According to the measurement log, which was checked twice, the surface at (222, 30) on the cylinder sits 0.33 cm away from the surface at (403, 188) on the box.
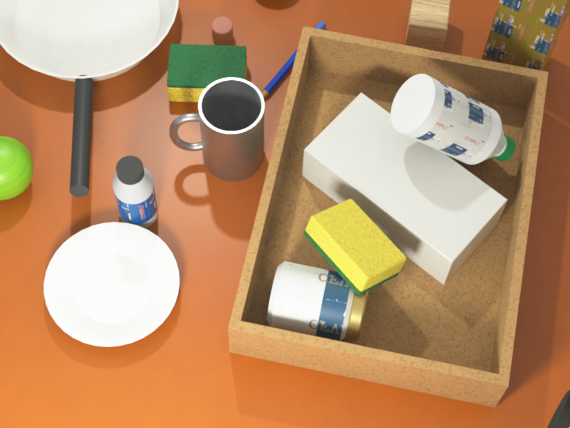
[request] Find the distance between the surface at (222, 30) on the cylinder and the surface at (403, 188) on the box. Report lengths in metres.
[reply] I think there's been a mix-up: it looks like 0.33 m, not 0.33 cm.
